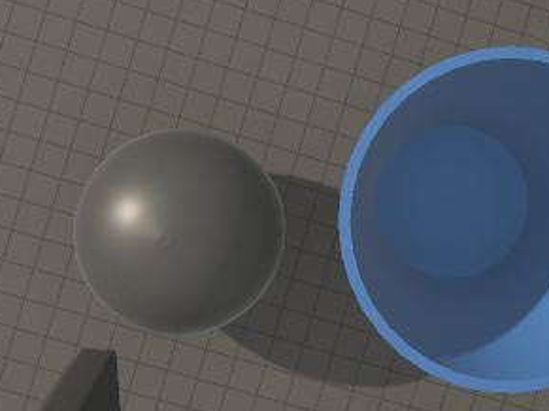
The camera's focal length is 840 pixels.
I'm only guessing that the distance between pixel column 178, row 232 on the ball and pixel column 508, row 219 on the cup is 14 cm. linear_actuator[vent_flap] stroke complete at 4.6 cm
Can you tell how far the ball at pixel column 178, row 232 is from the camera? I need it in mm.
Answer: 246 mm
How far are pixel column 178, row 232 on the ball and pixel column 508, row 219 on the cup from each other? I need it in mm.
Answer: 127 mm
